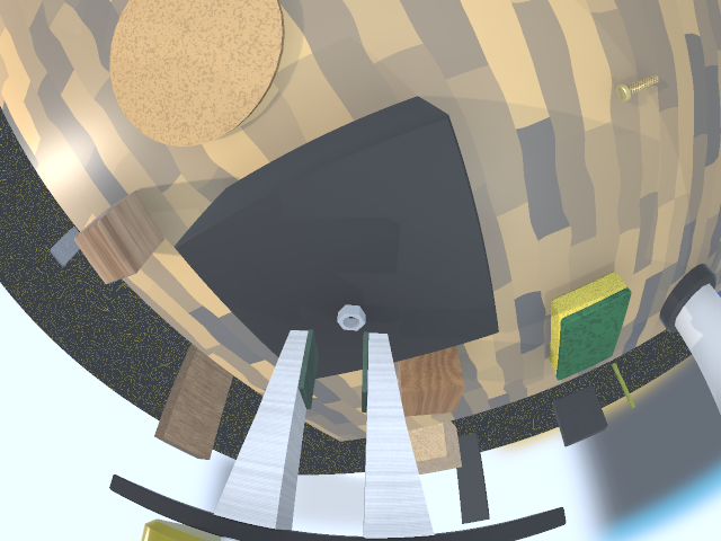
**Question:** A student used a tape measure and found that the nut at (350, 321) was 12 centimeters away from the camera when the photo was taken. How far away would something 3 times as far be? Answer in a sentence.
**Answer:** It works out to 36 centimeters.

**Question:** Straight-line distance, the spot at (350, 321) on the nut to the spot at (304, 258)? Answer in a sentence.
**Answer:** The direct distance between the spot at (350, 321) on the nut and the spot at (304, 258) works out to 3 centimeters.

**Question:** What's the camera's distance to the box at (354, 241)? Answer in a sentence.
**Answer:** Relative to the camera, the box at (354, 241) sits at a depth of 10 centimeters.

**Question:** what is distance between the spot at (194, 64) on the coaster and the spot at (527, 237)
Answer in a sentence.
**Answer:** A straight line from the spot at (194, 64) on the coaster to the spot at (527, 237) would be 20 centimeters long.

